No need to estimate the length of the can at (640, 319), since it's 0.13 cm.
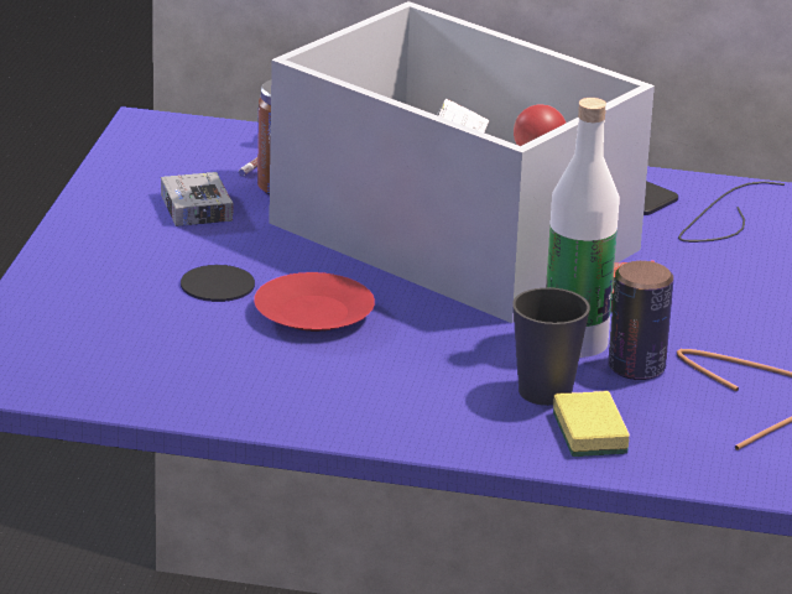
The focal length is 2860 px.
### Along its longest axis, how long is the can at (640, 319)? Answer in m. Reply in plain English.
I think there's been a mix-up: it looks like 0.13 metres, not 0.13 cm.

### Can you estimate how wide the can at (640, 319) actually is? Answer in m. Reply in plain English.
Just about 0.06 metres.

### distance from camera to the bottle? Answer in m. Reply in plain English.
Around 3.2 metres.

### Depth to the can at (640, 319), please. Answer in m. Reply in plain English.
That's 3.19 metres.

